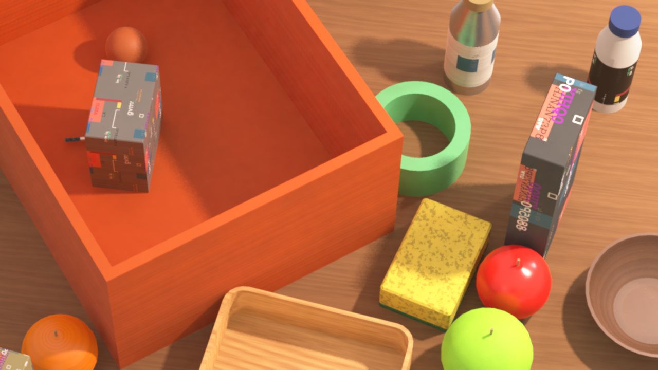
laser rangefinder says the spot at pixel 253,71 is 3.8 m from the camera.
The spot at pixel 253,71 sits 3.8 m from the camera.
